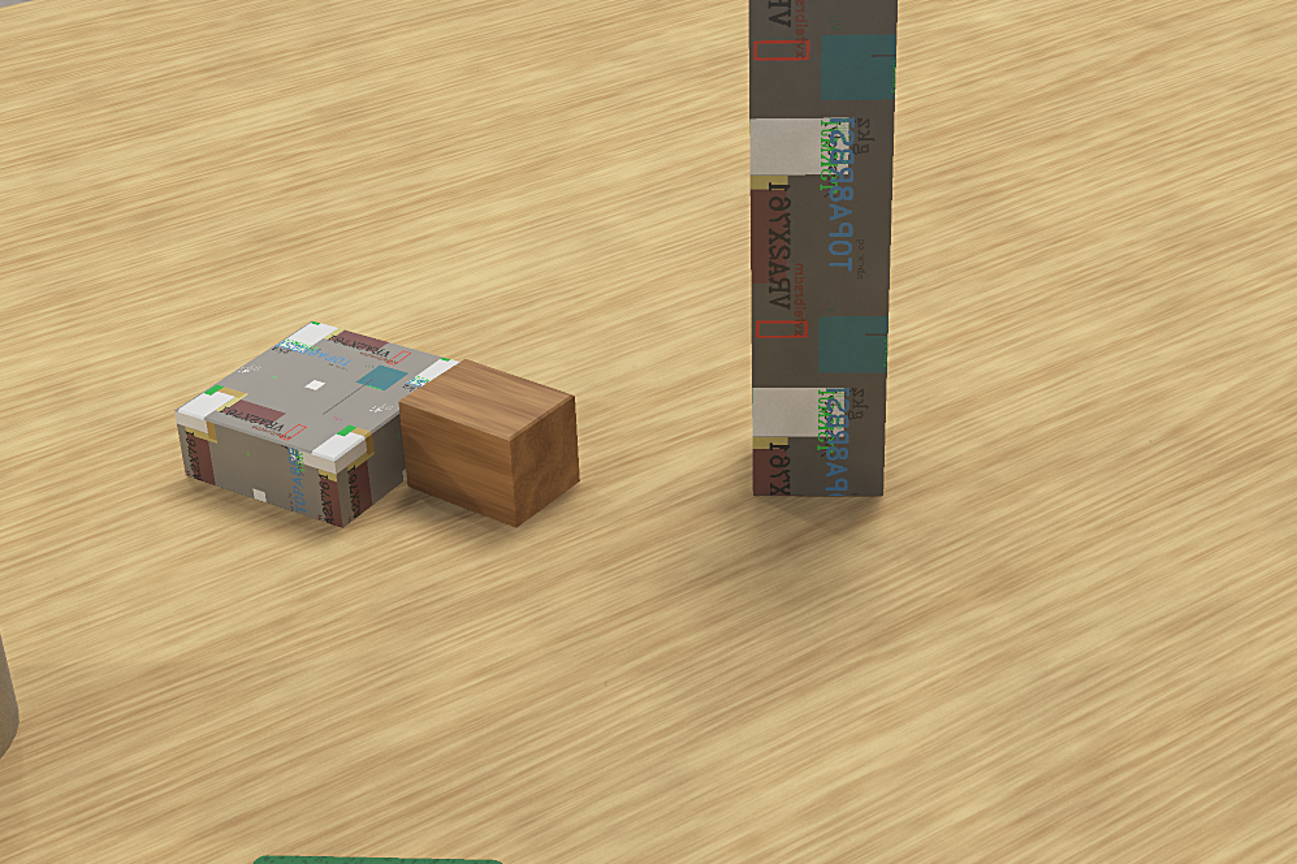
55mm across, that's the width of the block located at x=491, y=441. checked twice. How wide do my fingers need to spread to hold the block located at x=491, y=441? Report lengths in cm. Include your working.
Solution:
Physical span ≈ 5.5 cm, as given
There's nothing to calculate: the width is 5.5 cm.
